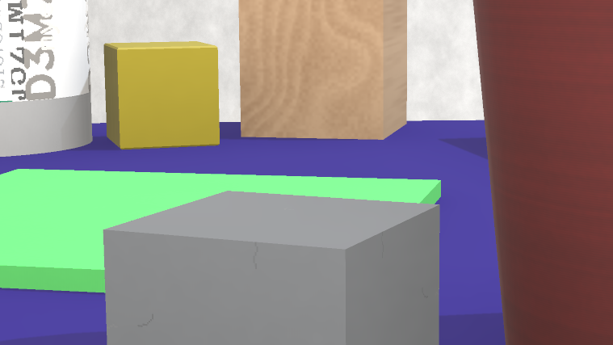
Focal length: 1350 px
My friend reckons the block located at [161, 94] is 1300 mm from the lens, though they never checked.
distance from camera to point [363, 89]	405 mm
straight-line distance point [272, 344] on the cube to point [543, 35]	51 mm
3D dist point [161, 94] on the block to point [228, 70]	2924 mm
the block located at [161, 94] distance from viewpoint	388 mm
